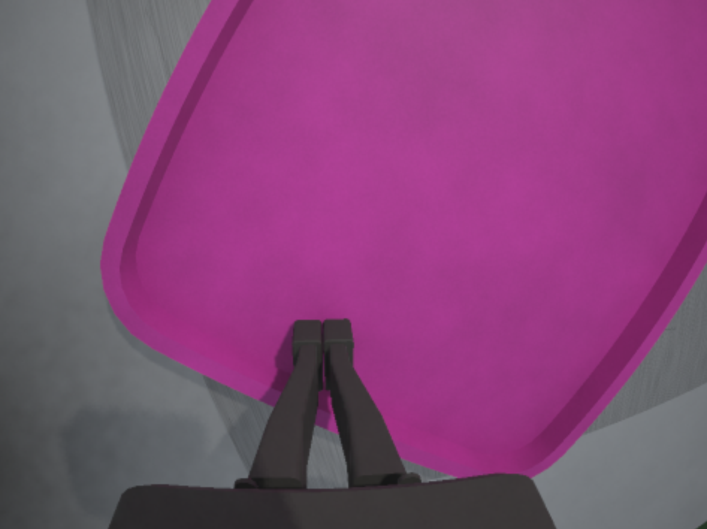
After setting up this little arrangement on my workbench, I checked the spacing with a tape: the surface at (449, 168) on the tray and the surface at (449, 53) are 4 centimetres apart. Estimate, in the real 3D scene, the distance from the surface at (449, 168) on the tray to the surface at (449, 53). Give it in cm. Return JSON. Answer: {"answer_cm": 4}
